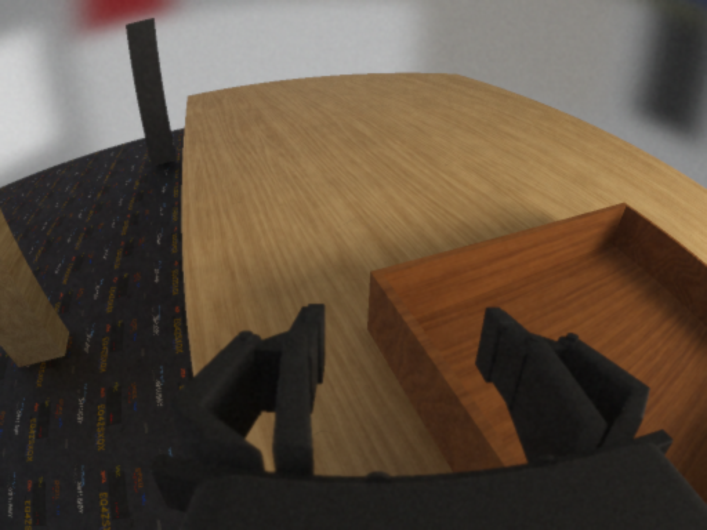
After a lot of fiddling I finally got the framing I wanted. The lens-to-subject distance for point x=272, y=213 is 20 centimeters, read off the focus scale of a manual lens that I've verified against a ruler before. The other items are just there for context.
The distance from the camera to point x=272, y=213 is 20 centimeters.
